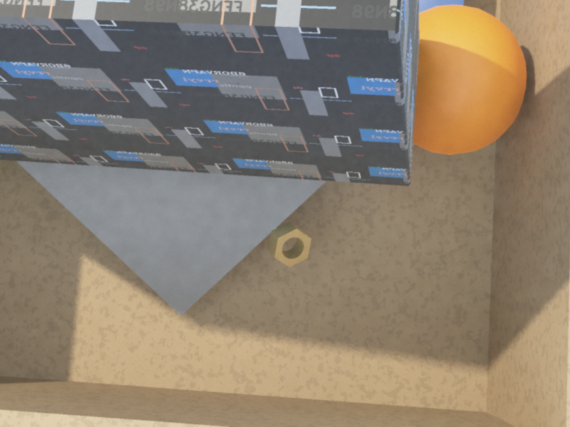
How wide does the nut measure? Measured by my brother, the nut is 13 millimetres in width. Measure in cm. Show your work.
True size = 1.3 cm, as given
Answer: 1.3 cm
